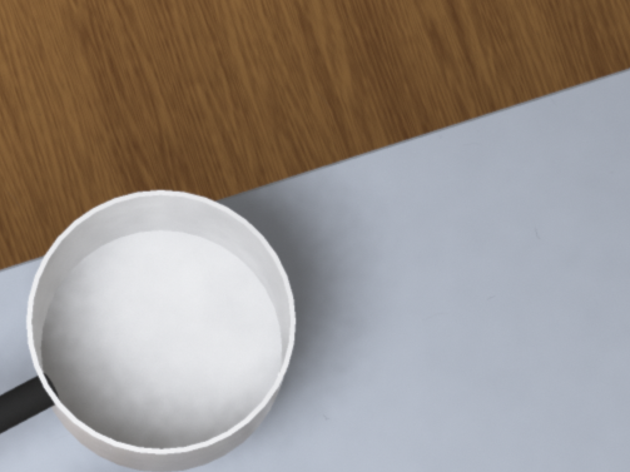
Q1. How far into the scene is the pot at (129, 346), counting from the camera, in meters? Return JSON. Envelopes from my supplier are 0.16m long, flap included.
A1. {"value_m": 2.14}

